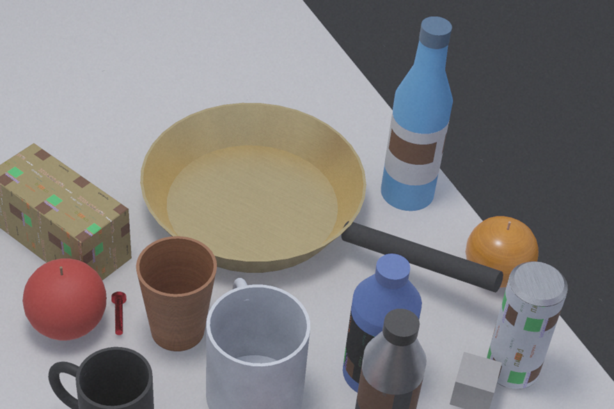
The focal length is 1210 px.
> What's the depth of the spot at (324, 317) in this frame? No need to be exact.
121 centimetres
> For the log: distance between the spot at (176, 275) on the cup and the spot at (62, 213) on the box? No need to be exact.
13 centimetres
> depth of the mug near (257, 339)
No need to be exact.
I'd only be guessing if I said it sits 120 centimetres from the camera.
115 centimetres
